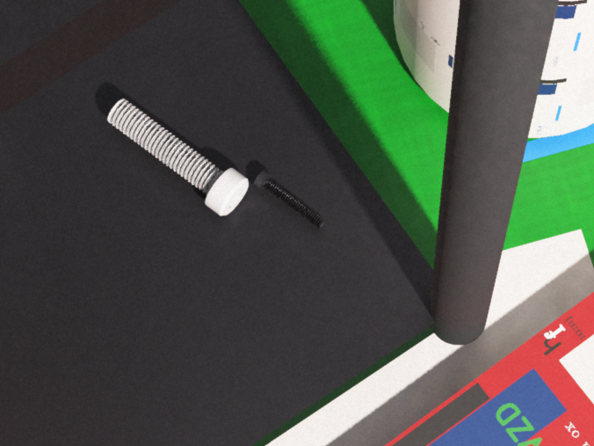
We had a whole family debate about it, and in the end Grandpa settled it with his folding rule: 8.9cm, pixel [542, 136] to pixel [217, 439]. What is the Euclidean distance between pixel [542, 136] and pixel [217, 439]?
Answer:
8.9cm
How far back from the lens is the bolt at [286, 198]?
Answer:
36.6cm
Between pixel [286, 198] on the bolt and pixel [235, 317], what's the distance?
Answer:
2.5cm
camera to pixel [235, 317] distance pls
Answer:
36.2cm
